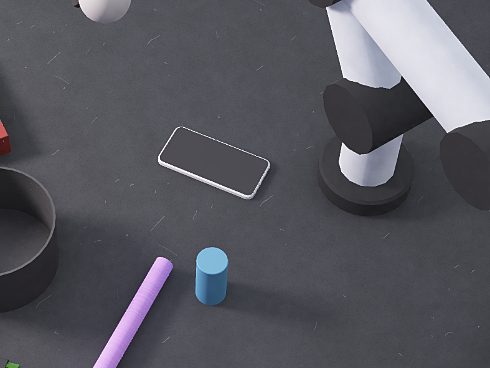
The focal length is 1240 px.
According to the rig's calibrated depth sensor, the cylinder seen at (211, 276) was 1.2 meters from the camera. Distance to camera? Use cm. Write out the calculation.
Distance ≈ 120.0 cm (given)
No estimate is needed, so the answer is 120.0 cm.
